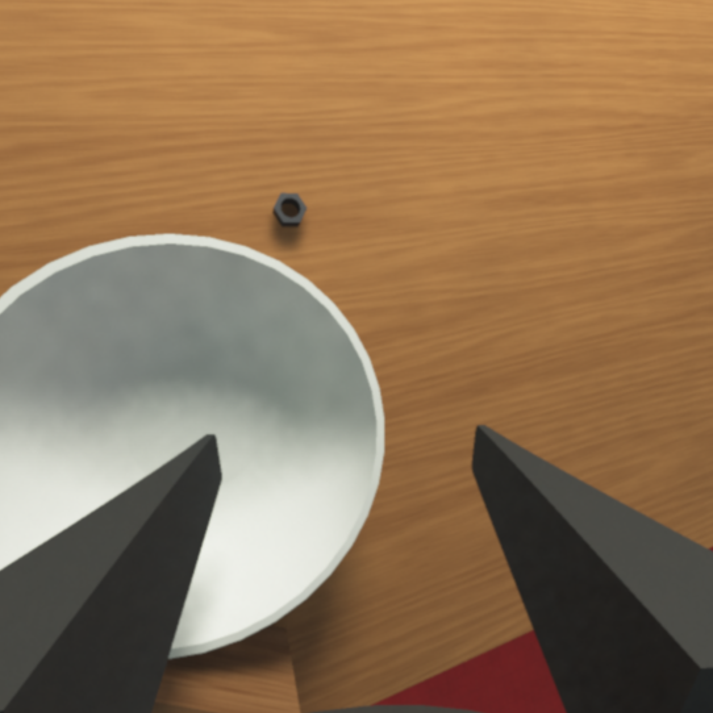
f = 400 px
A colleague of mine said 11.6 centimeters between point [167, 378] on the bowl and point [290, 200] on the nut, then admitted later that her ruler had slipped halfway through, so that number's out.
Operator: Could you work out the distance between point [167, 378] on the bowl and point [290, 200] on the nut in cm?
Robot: 9.3
